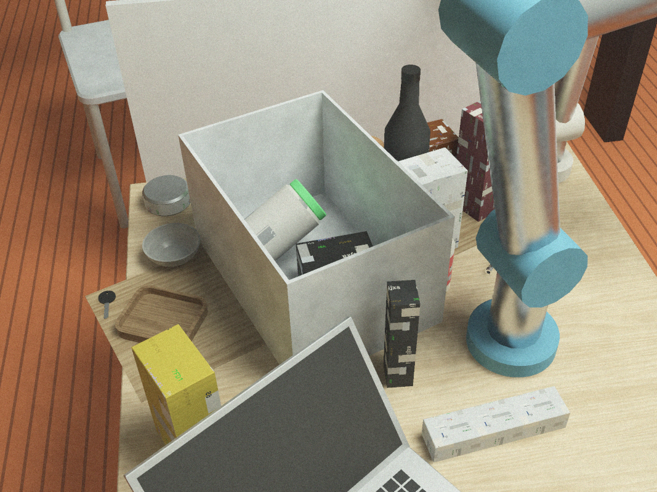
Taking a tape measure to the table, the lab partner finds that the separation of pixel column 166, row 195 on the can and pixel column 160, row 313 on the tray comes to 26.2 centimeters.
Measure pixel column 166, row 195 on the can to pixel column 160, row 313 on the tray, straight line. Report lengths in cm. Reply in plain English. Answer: Based on your figure, 26.2 centimeters.
